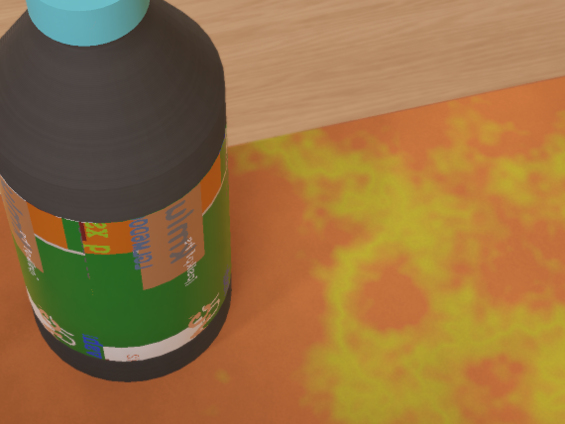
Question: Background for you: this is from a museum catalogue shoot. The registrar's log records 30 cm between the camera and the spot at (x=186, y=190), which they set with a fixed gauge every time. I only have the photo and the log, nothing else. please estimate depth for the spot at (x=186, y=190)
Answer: 30 cm.

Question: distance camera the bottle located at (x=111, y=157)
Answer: 28.3 cm.

